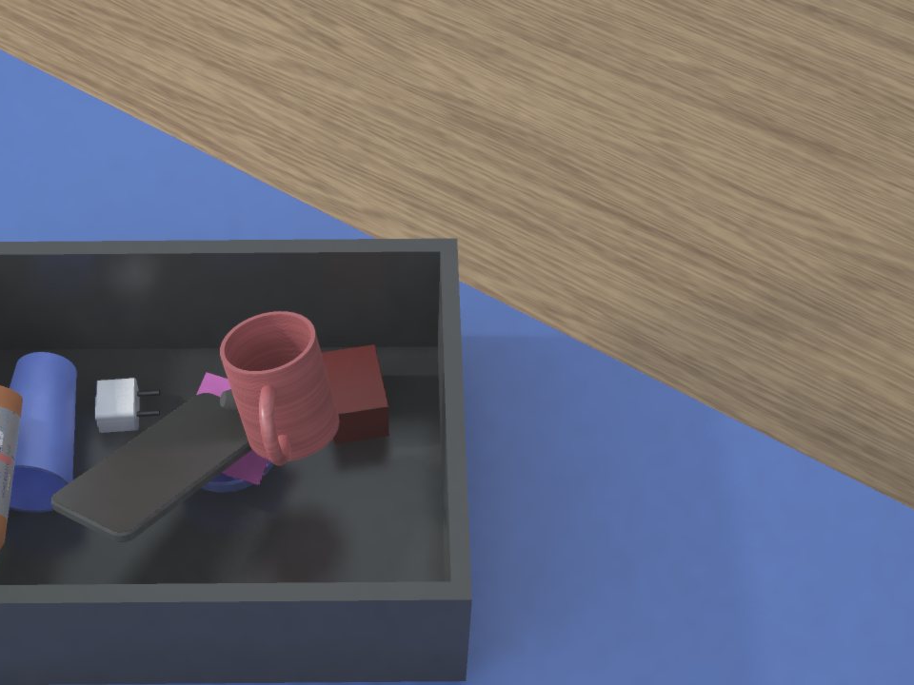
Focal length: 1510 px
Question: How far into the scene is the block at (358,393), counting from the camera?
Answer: 45 in

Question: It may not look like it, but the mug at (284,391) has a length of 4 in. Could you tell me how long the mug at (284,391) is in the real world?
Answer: 4 in

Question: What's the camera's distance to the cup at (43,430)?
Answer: 42 in

